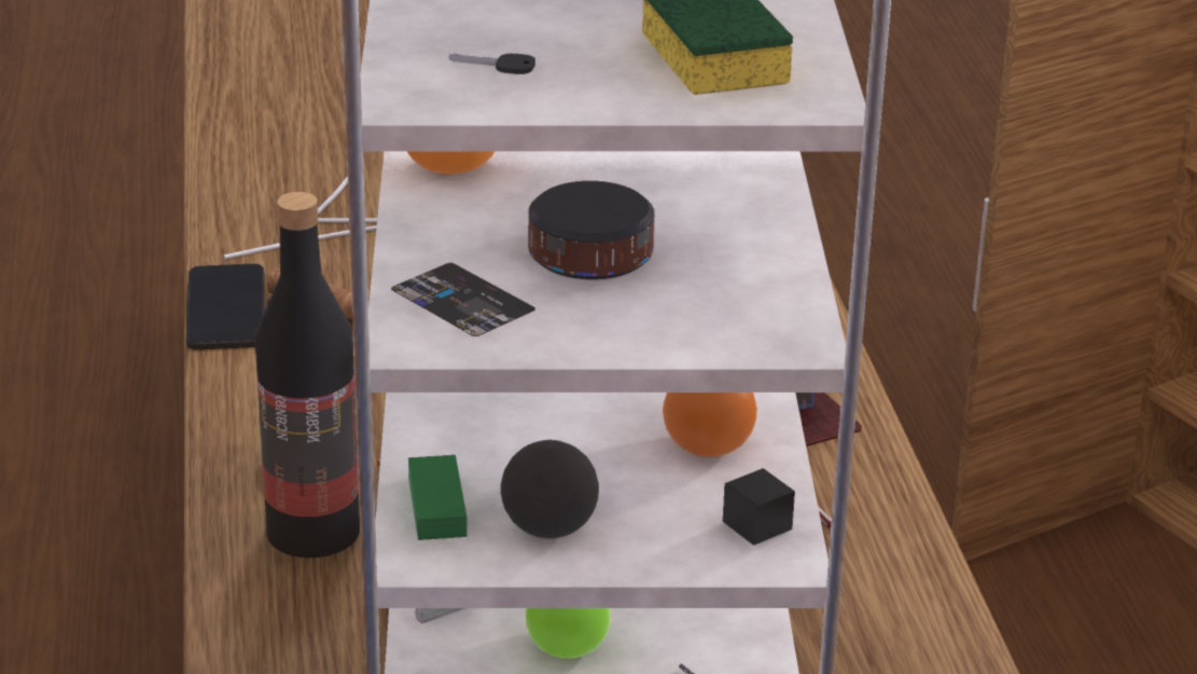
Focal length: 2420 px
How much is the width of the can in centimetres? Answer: Roughly 8 centimetres.
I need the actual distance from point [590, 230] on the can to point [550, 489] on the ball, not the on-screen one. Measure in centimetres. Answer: About 17 centimetres.
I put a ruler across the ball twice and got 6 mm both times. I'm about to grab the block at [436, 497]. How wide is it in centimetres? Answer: Maybe 4 centimetres.
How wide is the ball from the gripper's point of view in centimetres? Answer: It looks closer to 6 centimetres, so I'd double-check that 6 mm.
